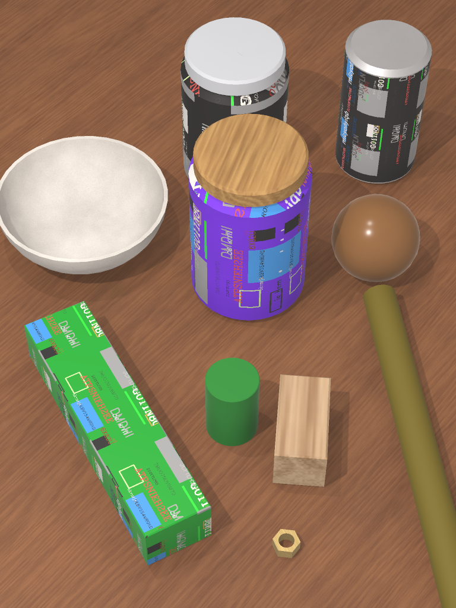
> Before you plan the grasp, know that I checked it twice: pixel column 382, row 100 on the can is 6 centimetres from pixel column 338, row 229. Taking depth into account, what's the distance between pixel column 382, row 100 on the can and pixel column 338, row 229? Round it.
6 centimetres
